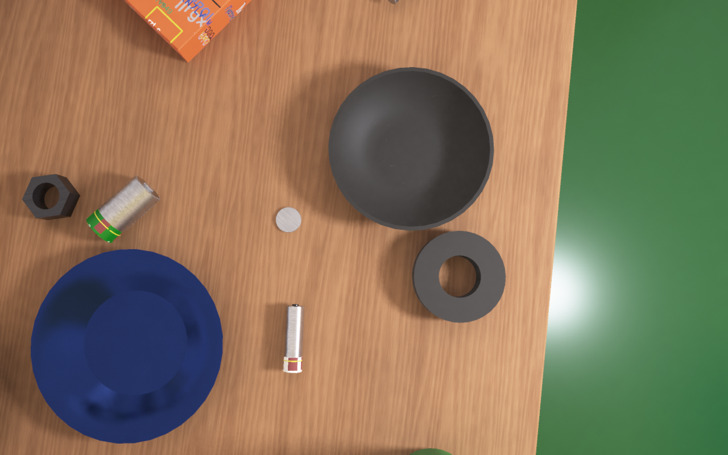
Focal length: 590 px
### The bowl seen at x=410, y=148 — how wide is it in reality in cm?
12.5

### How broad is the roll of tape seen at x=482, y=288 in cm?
7.1

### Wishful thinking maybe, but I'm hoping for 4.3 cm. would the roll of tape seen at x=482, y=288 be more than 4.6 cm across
Yes

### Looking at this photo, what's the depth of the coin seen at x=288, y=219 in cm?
46.5

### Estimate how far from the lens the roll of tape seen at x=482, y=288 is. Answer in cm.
44.4

